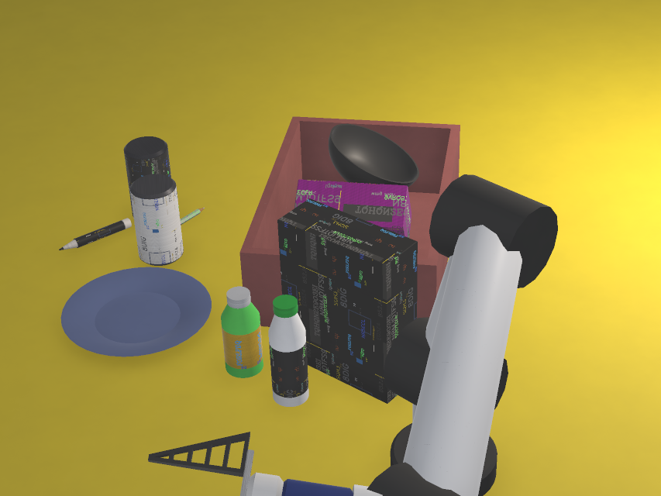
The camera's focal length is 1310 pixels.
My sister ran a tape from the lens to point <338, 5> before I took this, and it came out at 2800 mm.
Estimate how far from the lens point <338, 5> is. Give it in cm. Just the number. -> 280
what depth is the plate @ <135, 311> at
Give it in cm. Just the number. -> 190
